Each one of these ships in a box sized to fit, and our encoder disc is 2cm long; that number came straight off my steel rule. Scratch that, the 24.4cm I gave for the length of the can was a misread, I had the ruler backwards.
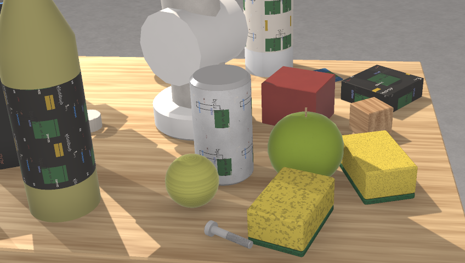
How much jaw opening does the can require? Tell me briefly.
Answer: 6.4cm
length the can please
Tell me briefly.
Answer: 13.3cm.
